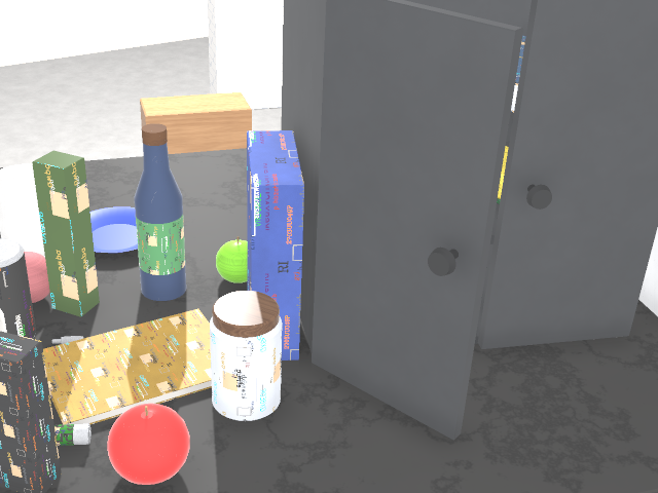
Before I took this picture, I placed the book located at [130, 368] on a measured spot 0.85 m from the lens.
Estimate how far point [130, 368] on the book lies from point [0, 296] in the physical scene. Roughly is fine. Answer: about 0.14 m
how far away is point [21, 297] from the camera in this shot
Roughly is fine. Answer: about 0.86 m
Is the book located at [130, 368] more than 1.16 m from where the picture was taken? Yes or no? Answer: no
